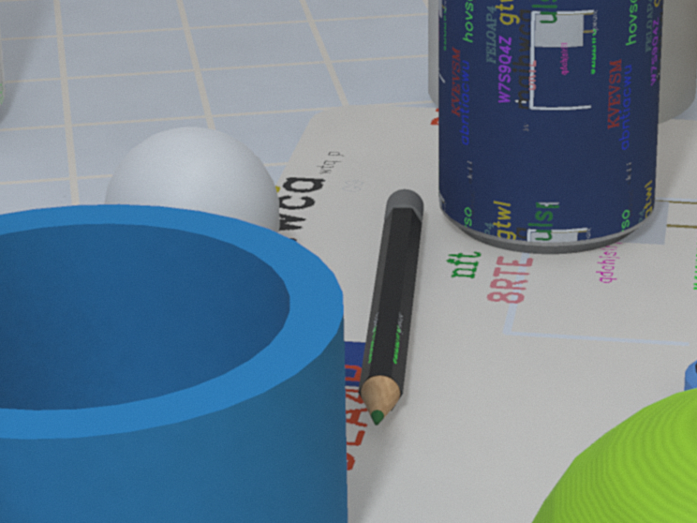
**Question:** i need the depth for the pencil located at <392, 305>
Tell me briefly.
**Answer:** That's 49.3 cm.

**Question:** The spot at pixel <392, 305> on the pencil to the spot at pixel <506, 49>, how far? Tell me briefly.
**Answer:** Looks like 6.7 cm.

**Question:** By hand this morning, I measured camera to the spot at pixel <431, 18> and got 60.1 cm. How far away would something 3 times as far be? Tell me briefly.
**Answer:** That comes to 180.3 cm.

